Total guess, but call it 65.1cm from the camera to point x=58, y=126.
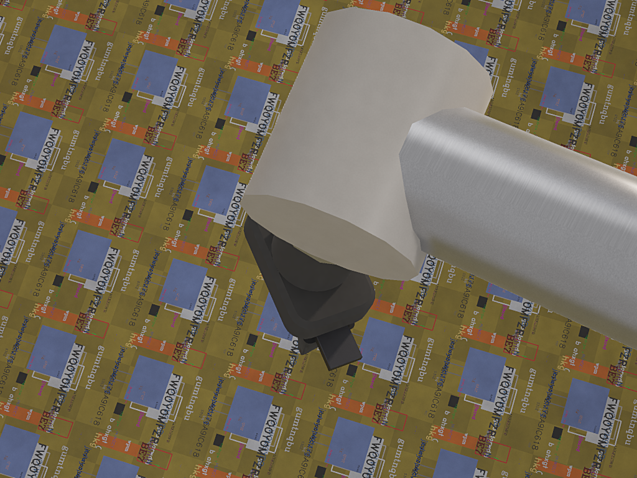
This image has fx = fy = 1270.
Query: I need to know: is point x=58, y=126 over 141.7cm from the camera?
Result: Yes.
